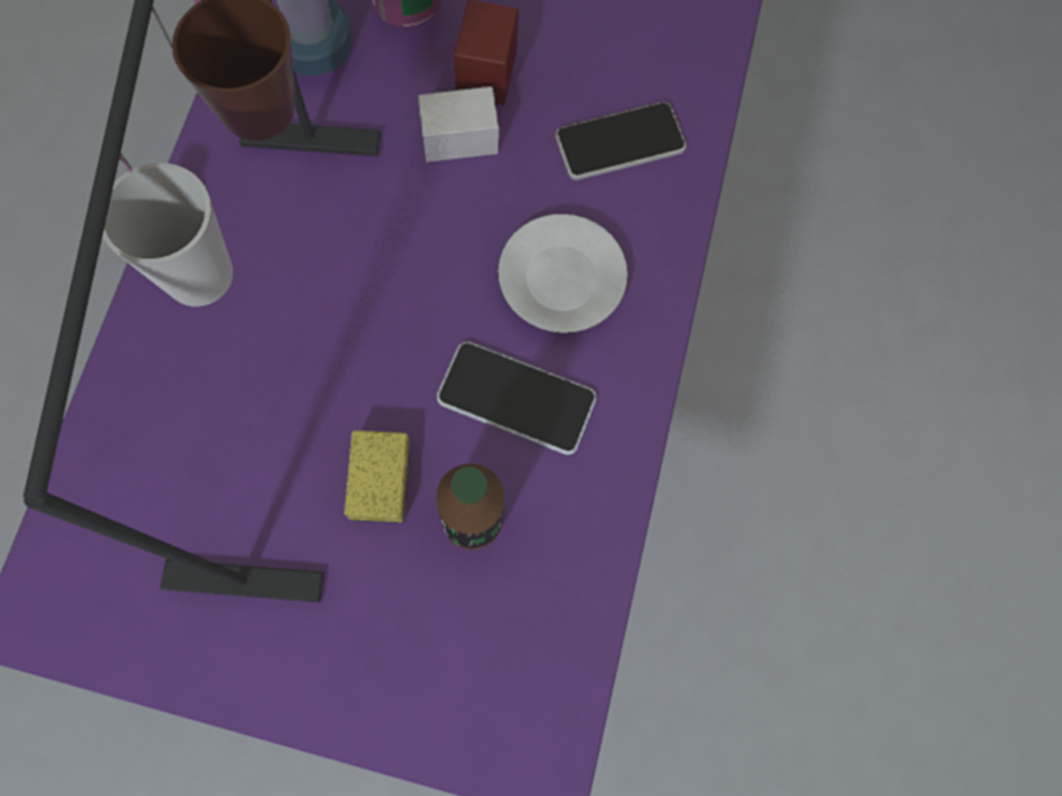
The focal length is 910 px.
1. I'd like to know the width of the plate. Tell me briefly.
About 138 millimetres across.
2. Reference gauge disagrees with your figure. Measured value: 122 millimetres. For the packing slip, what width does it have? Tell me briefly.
It's 122 millimetres, as stated.
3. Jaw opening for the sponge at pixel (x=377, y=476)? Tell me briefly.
51 millimetres wide.
